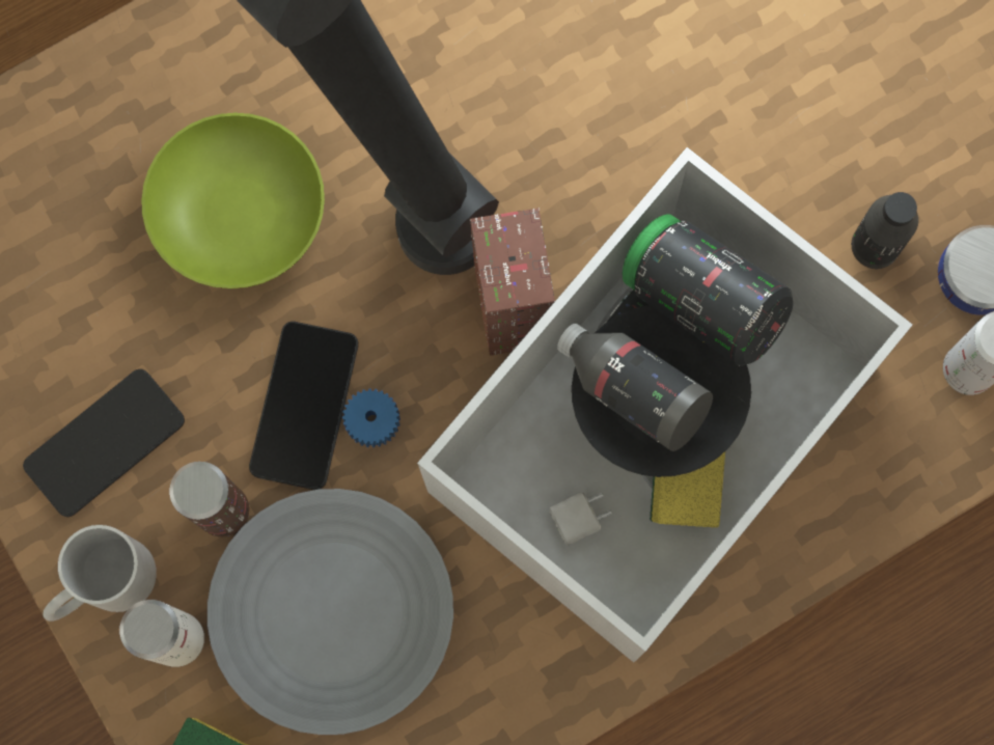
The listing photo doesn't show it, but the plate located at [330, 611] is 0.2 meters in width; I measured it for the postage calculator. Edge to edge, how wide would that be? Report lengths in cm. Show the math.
Actual size ≈ 20.0 cm (your figure)
So the width is 20.0 cm.
